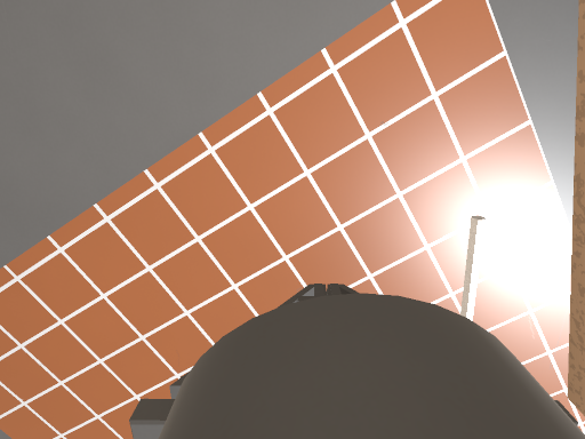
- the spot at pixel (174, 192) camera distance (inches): 4.6
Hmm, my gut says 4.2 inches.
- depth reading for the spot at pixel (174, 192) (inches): 4.6
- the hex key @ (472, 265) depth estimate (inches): 4.7
